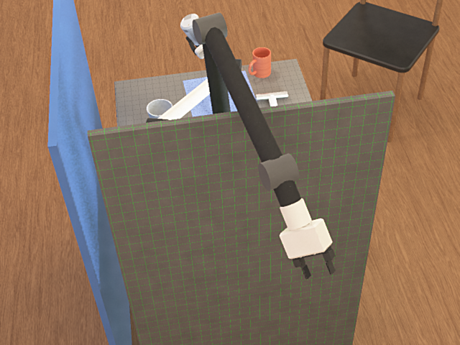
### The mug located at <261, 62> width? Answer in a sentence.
I'd say 7 cm.

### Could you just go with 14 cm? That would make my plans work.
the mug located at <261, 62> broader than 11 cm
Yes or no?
No

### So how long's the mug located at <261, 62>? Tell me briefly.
Maybe 11 cm.

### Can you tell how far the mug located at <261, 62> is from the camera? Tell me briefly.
About 251 cm.

